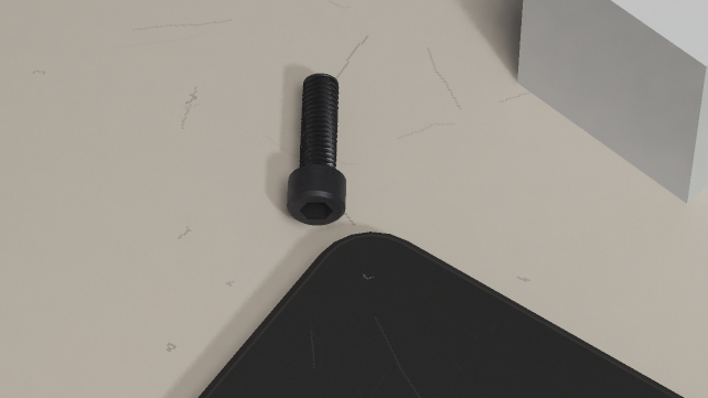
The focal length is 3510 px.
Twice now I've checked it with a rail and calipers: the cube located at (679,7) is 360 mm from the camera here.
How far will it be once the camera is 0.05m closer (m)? That comes to 0.31m.
